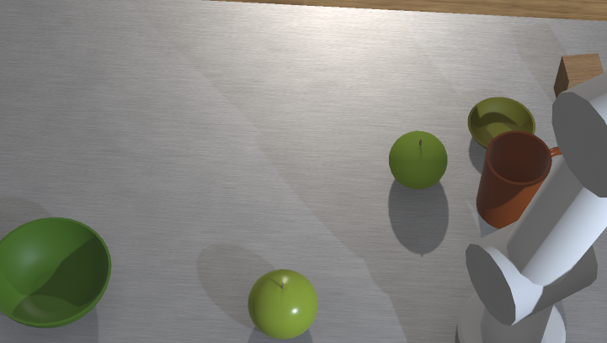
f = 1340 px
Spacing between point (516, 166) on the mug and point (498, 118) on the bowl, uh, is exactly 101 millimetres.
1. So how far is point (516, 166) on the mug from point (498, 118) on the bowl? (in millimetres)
101
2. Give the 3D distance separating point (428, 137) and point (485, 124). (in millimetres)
122
